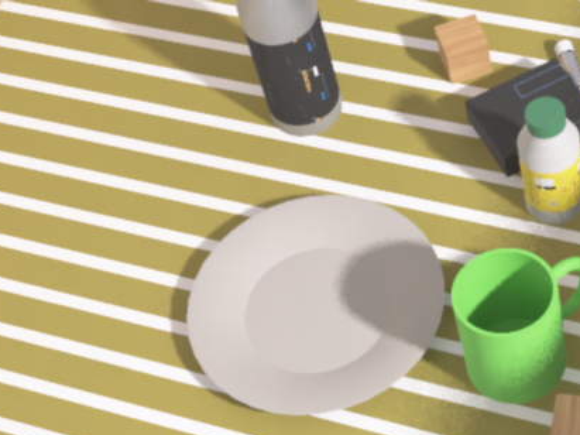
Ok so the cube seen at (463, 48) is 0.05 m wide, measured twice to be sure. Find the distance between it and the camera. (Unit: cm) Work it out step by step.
Real size ≈ 5.0 cm (as stated)
Edge pixels: (440, 56), (486, 41)
Size in the image = sqrt((486 - 440)^2 + (56 - 41)^2) = 48 px
Focal length ≈ 1800 px
Distance = focal length * real size / size in the image = 1800 * 5.0 / 48 = 187.5 cm
